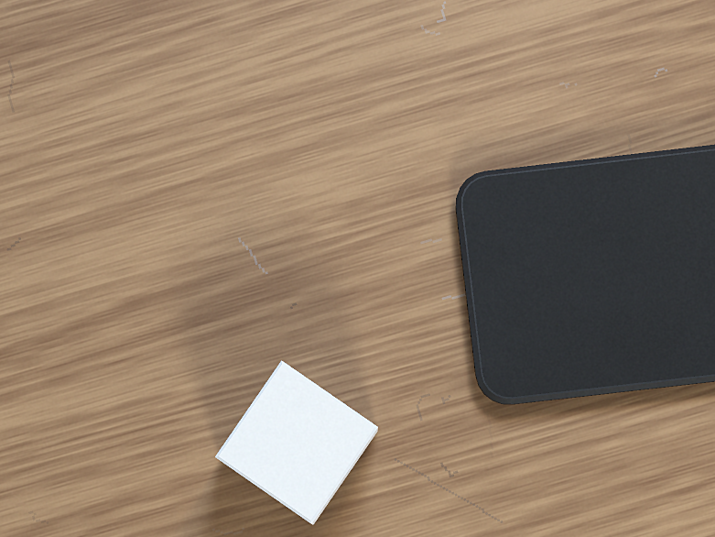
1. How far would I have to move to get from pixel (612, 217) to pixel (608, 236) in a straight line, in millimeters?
6 millimeters
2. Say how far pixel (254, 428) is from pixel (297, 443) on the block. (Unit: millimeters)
13 millimeters
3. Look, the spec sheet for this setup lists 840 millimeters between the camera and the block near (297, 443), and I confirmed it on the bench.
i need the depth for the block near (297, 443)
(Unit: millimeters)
840 millimeters
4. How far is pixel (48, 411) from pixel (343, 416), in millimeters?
91 millimeters
